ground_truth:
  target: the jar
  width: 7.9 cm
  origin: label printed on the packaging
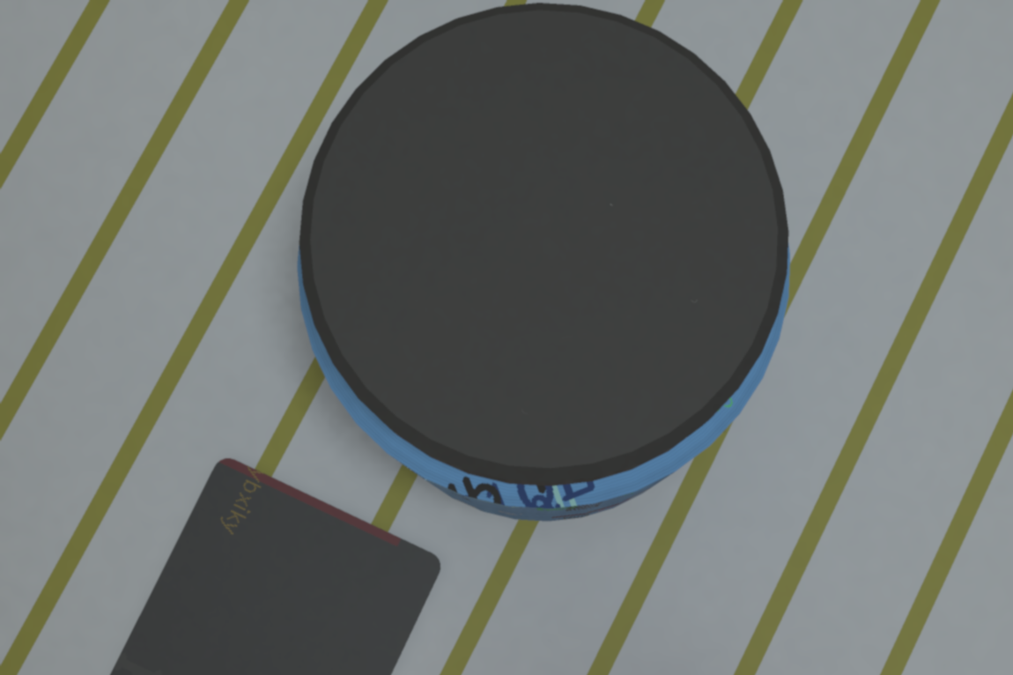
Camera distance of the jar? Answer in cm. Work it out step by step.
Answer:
Actual size ≈ 7.9 cm (from the question)
Edges: (341, 402), (746, 109)
Apparent size = √((746 - 341)² + (402 - 109)²) = 500 px
Focal length ≈ 1470 px
Depth = focal length · actual size / apparent size = 1470 · 7.9 / 500 = 23.2 cm
